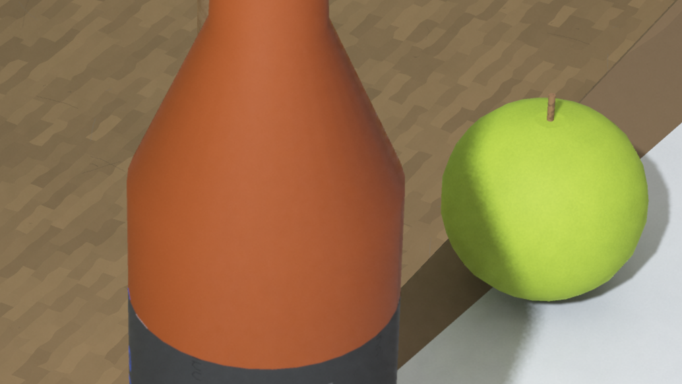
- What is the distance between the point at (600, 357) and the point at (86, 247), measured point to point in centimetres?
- 120.6 centimetres
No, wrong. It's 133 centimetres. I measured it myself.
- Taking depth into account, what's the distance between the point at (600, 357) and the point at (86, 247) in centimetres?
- 133 centimetres
